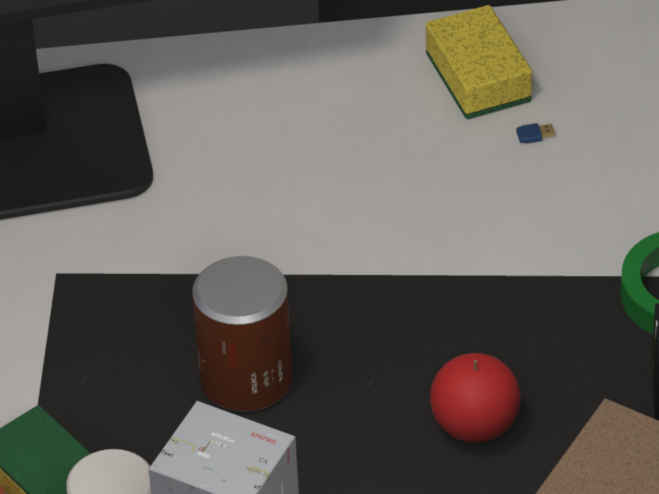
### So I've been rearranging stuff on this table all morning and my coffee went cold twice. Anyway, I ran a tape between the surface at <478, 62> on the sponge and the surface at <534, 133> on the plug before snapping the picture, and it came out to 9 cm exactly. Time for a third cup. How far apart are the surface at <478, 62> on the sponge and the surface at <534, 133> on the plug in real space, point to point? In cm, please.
9 cm

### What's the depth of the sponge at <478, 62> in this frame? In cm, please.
approx. 294 cm

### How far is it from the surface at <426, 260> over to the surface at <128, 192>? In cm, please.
approx. 29 cm

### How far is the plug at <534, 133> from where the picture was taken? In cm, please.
approx. 291 cm

